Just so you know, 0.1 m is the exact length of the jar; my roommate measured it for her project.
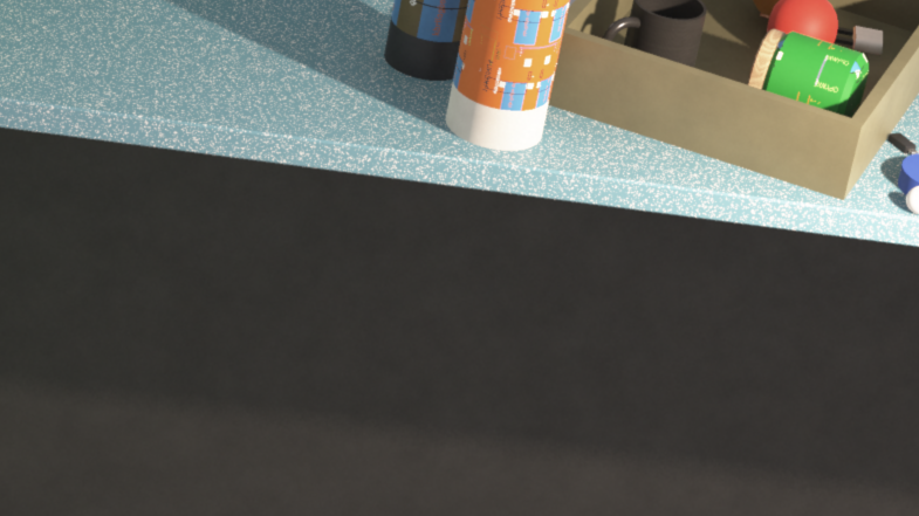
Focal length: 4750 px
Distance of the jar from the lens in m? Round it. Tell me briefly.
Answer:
That's 4.2 m.
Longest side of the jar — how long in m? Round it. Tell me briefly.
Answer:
It's 0.1 m, as stated.
